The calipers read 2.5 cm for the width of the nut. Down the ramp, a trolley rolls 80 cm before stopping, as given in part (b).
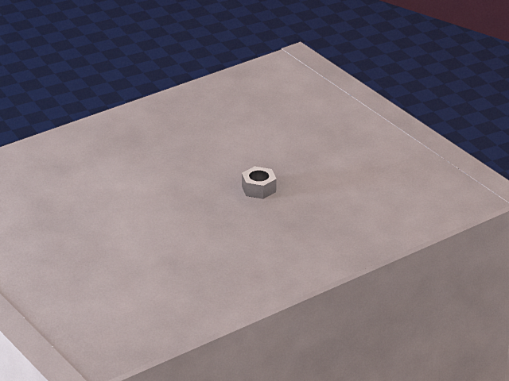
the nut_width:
2.5 cm
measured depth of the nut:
131.7 cm
